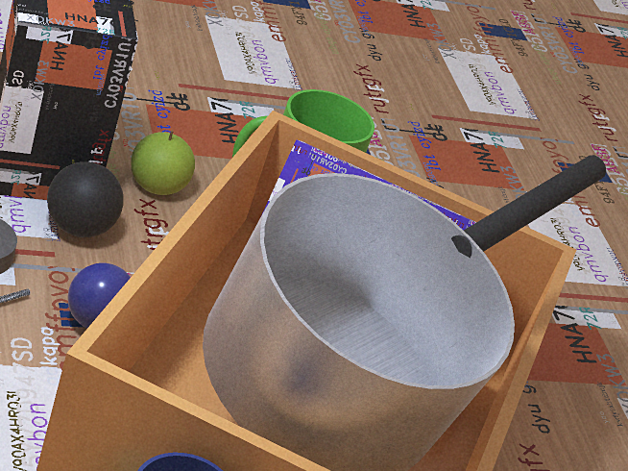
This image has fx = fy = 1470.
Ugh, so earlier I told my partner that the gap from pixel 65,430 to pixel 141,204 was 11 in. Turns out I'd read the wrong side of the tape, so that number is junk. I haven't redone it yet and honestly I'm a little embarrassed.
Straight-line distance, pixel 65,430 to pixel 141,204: 14.3 in.
